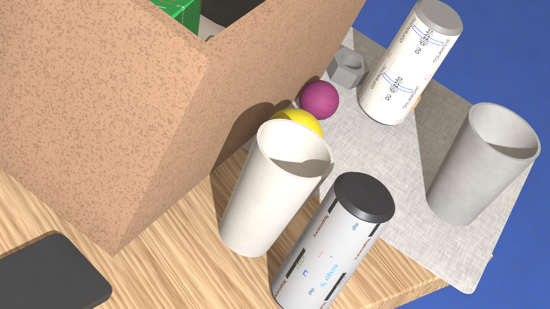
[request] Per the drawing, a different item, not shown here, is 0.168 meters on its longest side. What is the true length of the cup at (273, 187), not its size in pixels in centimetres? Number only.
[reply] 12.4
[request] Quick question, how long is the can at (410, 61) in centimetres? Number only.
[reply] 13.9
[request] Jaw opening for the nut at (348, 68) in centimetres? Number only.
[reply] 4
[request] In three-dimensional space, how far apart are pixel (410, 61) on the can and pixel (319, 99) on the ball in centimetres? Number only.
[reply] 9.8
